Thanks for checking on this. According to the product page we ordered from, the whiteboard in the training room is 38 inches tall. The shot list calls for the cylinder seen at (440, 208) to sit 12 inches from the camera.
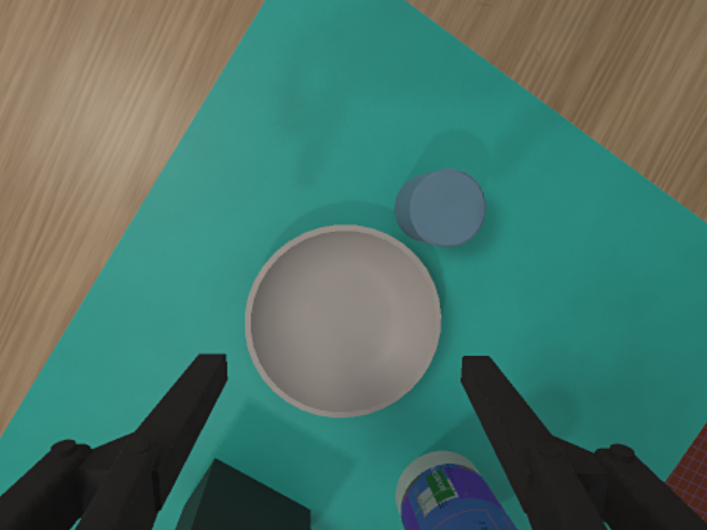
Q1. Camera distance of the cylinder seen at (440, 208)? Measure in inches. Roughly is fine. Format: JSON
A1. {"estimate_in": 9}

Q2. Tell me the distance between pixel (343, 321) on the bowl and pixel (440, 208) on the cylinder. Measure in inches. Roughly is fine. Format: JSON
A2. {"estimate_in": 3}

